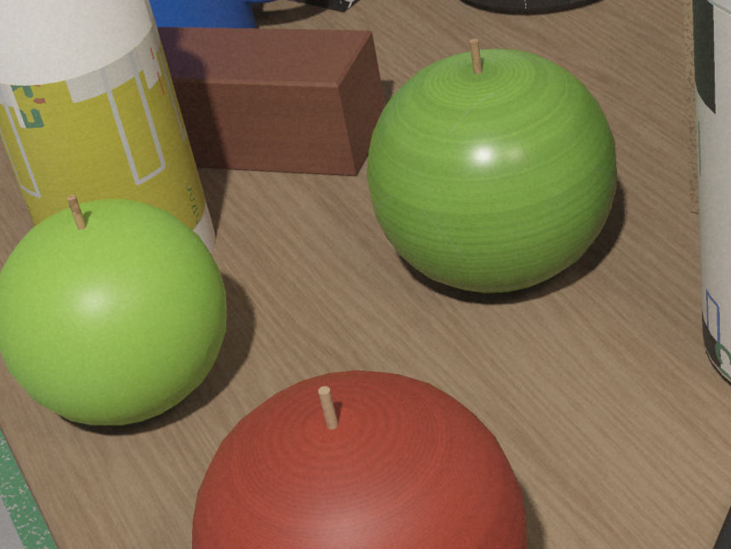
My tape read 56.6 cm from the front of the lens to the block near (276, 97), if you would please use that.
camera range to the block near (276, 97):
56.6 cm
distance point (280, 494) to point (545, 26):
35.8 cm
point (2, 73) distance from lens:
48.2 cm
